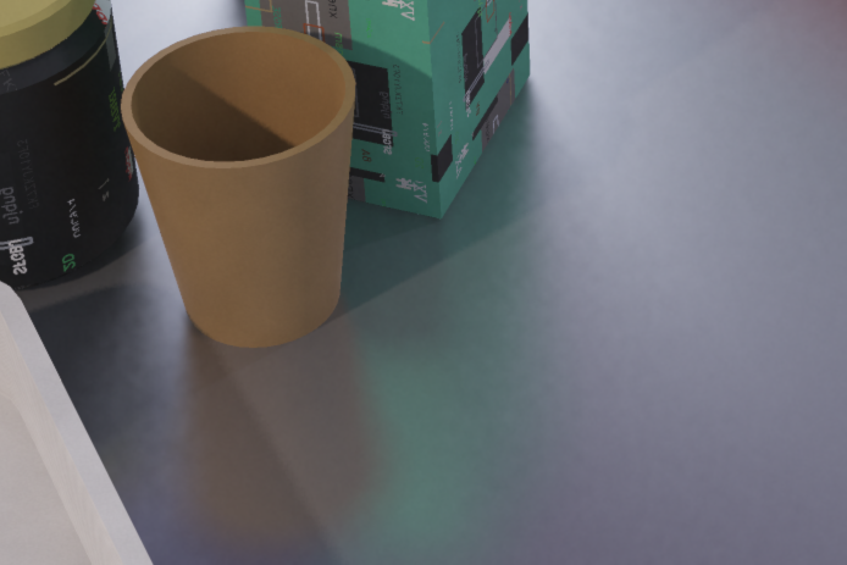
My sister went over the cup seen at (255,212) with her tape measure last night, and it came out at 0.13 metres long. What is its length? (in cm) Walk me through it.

Real span = 13.0 cm, as given
Answer: 13.0 cm
